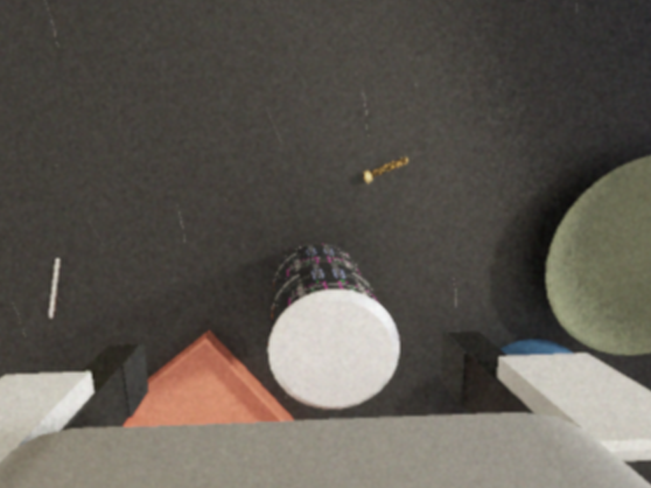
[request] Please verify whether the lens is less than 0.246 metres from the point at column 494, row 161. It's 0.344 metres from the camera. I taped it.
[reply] No.
